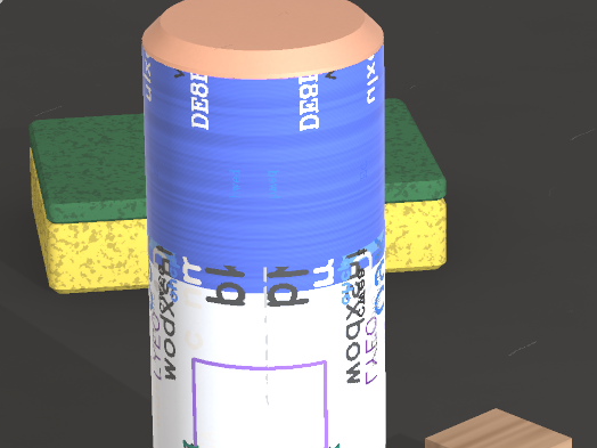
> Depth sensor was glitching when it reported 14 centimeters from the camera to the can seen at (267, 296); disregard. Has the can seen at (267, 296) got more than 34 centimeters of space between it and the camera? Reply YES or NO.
YES.
